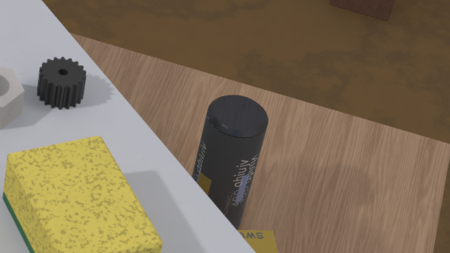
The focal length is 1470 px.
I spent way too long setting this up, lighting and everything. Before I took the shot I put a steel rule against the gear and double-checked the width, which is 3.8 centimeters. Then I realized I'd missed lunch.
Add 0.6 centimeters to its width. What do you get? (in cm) 4.4 centimeters
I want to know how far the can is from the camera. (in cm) 149.9 centimeters
